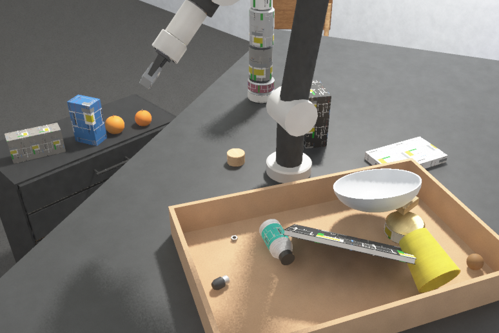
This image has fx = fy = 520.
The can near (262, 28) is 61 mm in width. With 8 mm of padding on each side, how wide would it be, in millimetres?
77 mm
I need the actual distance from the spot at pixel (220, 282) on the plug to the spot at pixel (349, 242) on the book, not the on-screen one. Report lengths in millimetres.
222 mm
